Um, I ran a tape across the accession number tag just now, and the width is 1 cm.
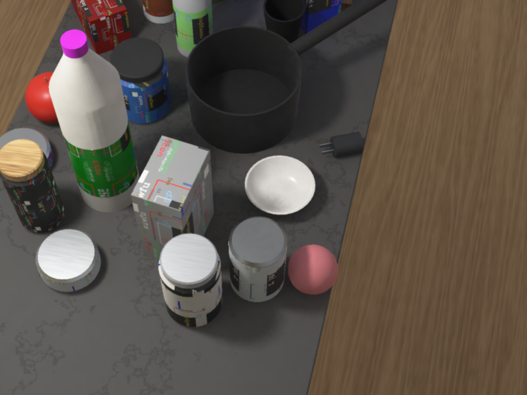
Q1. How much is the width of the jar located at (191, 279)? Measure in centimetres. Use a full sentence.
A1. The physical width of the jar located at (191, 279) comes out to 7.3 centimetres.

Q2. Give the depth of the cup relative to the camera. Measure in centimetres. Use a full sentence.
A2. The cup sits 134.8 centimetres from the camera.

